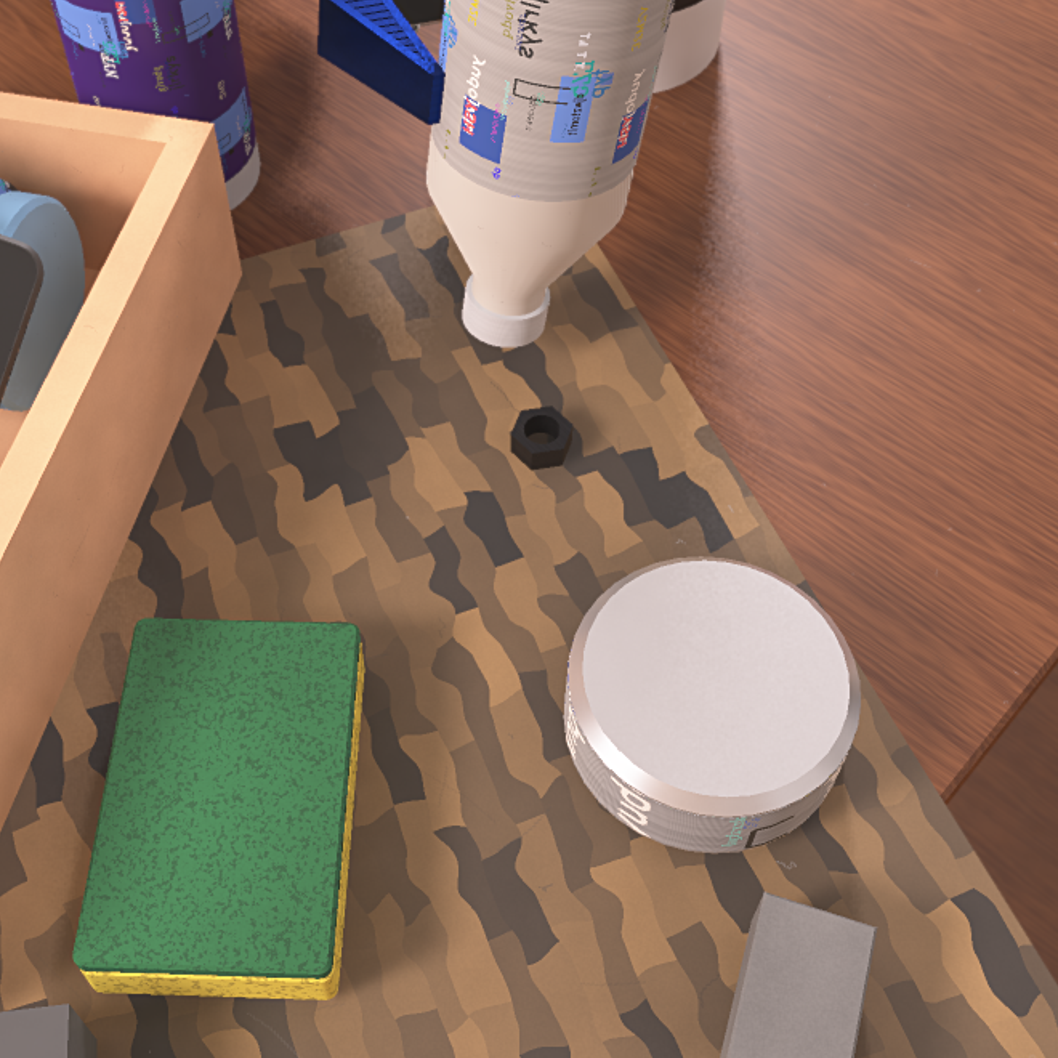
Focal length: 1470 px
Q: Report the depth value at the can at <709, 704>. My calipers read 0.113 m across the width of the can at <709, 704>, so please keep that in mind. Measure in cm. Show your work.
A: Actual size ≈ 11.3 cm (your figure)
Edge pixels: (574, 641), (841, 766)
Size in the image = √((841 − 574)² + (766 − 641)²) = 295 px
Depth = focal length × actual size ÷ size in the image = 1470 × 11.3 ÷ 295 = 56.3 cm
